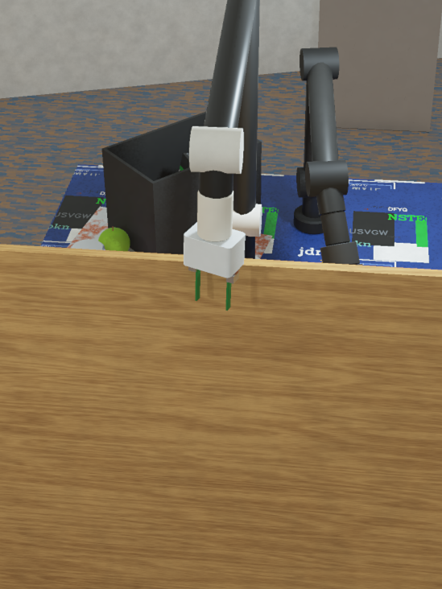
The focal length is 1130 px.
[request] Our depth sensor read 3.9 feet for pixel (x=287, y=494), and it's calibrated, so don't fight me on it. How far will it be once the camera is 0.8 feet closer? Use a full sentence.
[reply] Going by the figure you gave, it's 3.1 feet.
